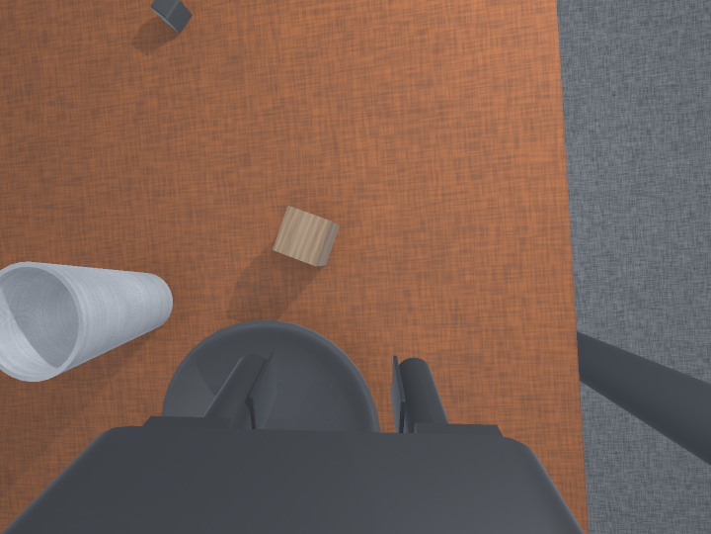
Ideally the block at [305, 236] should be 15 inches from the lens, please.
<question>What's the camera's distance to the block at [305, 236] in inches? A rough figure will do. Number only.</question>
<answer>9</answer>
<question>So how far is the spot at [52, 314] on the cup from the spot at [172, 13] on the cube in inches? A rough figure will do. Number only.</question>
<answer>10</answer>
